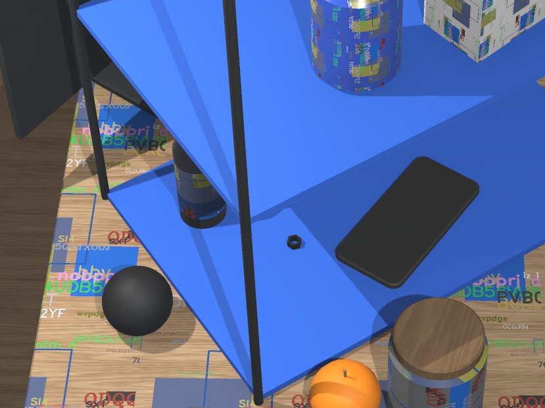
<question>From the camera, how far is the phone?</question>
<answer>5.6 ft</answer>
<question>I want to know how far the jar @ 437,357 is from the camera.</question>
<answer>4.9 ft</answer>
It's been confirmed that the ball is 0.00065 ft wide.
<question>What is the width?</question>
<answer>About 0.2 ft, going by the photo. Is 0.00065 ft a typo?</answer>
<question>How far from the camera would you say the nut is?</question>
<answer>5.6 ft</answer>
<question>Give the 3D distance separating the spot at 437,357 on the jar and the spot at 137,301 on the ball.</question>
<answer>1 ft</answer>
